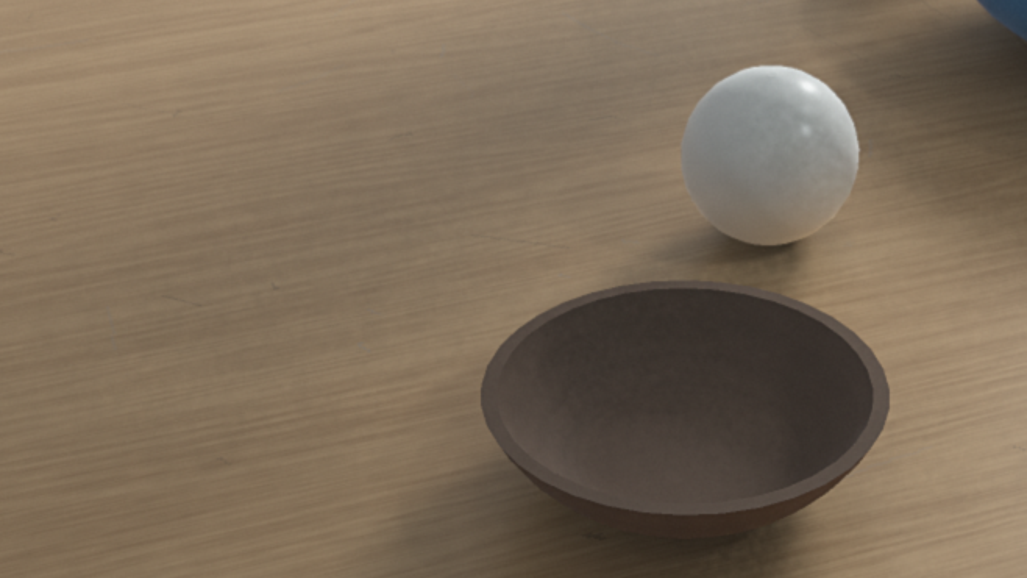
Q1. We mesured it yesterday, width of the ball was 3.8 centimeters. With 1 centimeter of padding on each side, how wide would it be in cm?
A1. 5.8 centimeters

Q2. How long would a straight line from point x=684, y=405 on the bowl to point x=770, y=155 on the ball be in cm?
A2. 6.4 centimeters

